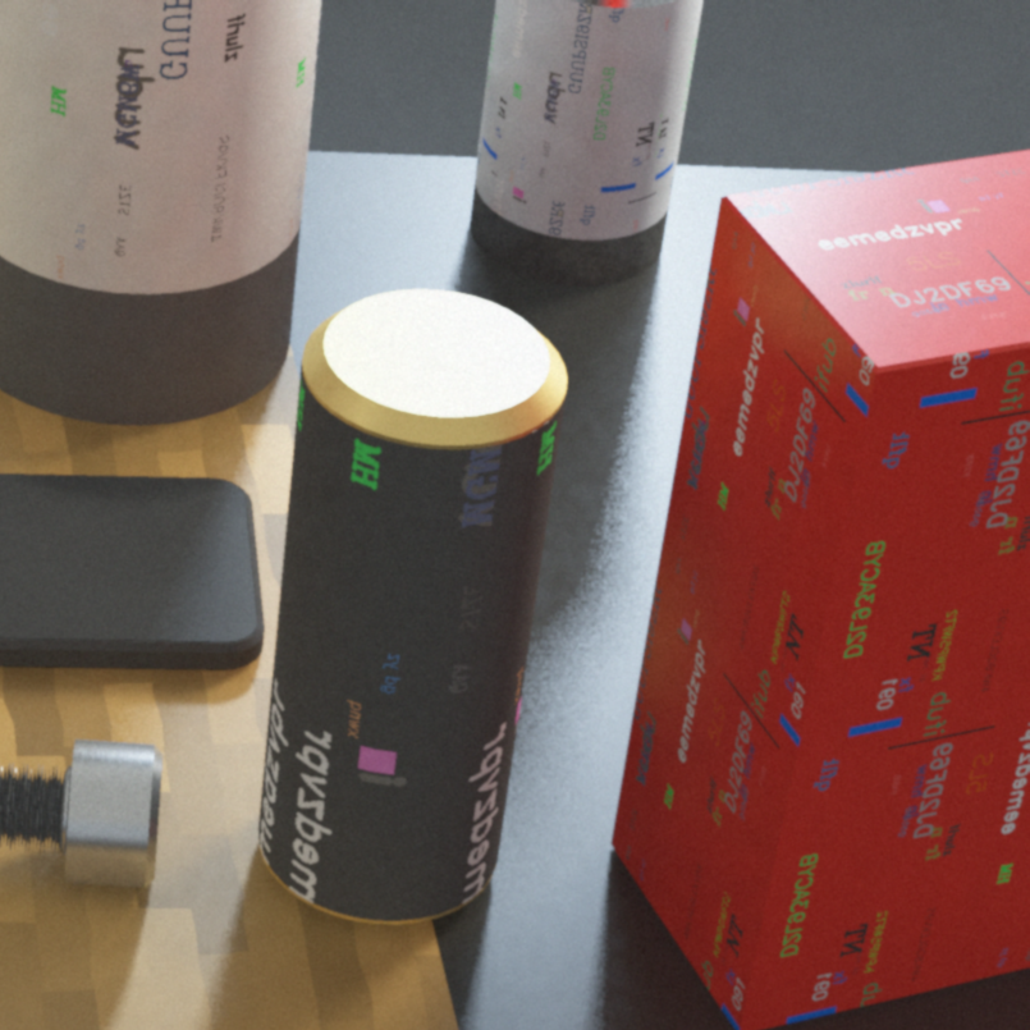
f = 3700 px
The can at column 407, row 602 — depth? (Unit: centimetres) The can at column 407, row 602 sits about 73.9 centimetres away.
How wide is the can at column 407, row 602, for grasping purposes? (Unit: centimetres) I'd put it at 5.2 centimetres.
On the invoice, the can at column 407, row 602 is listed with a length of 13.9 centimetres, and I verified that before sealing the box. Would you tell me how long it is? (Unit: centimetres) 13.9 centimetres end to end.
